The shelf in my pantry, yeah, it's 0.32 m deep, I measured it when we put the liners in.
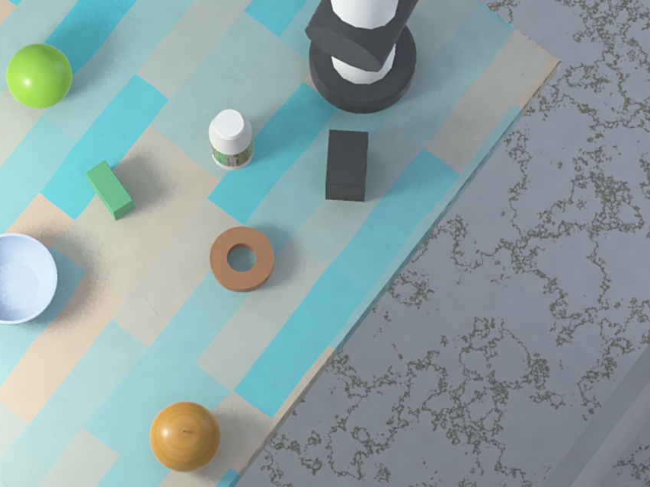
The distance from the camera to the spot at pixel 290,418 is 3.88 m.
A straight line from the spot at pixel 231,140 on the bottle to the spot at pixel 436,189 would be 0.24 m long.
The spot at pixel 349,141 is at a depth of 2.92 m.
